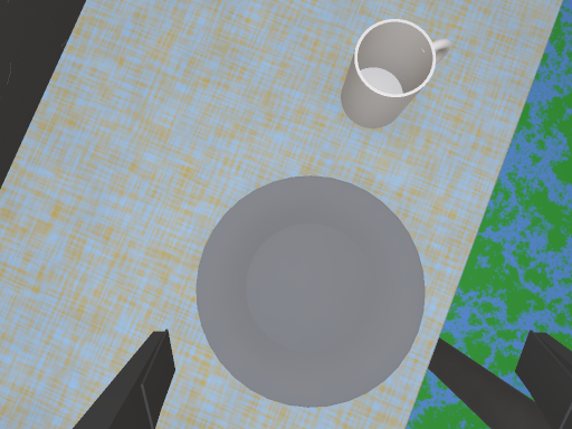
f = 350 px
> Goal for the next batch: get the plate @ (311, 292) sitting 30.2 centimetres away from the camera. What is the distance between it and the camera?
around 41.3 centimetres
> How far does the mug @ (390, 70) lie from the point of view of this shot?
around 42.6 centimetres
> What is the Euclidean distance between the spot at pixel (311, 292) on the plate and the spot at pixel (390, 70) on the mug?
around 28.4 centimetres
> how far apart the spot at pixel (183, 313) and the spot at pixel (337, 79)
around 34.1 centimetres
